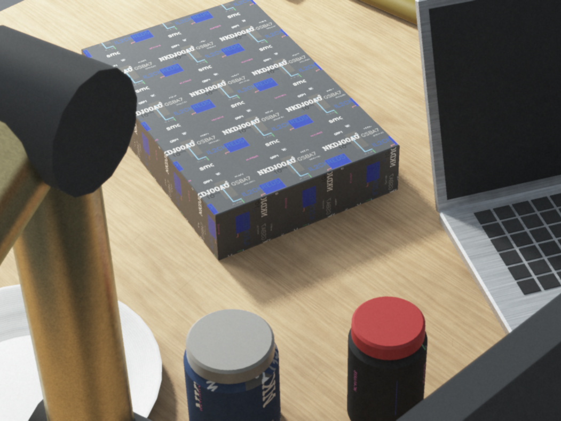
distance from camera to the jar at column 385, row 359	105 centimetres.
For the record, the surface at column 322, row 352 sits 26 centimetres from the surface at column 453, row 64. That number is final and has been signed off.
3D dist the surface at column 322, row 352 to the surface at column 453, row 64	26 centimetres.
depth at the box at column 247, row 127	121 centimetres.
